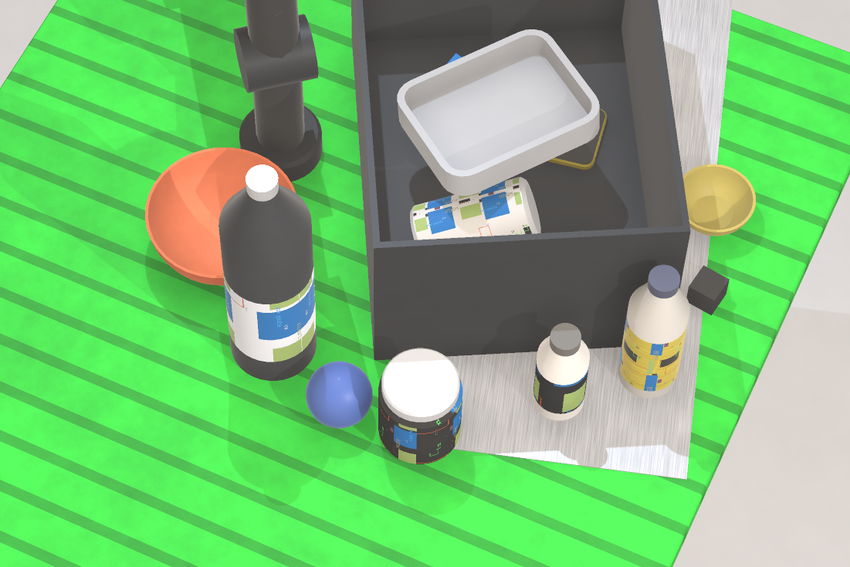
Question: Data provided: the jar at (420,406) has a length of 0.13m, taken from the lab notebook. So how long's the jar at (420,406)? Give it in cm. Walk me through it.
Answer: Physical size ≈ 13.0 cm, as given
So the length is 13.0 cm.
